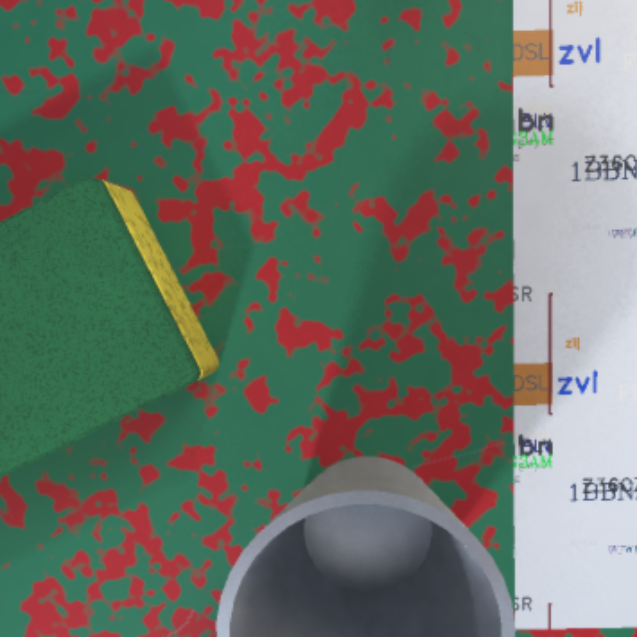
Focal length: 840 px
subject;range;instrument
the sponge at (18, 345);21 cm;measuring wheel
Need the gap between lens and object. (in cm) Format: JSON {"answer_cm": 21}
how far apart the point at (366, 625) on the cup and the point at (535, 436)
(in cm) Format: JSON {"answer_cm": 7}
